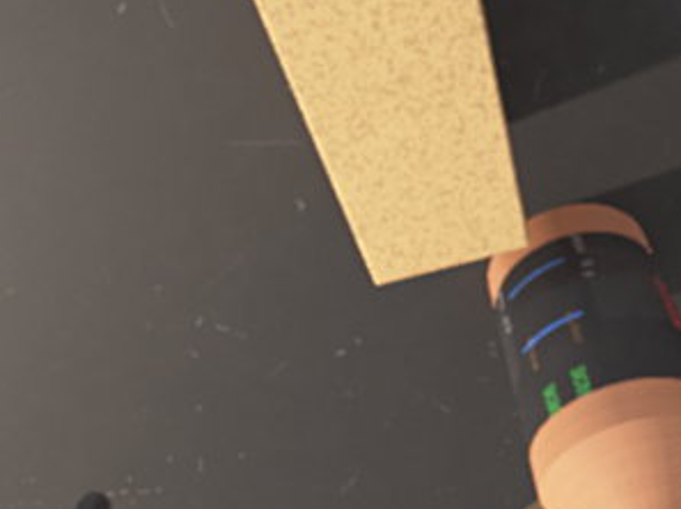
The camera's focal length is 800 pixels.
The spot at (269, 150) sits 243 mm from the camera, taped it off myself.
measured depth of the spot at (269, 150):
243 mm.
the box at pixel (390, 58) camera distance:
165 mm.
